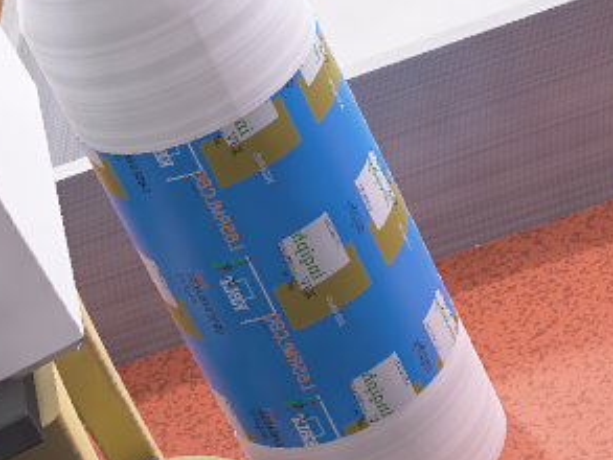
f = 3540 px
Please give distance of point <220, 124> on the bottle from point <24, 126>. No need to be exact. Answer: 39 cm
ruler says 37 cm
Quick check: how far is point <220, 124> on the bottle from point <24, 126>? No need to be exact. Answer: 37 cm
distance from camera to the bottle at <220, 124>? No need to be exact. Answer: 93 cm
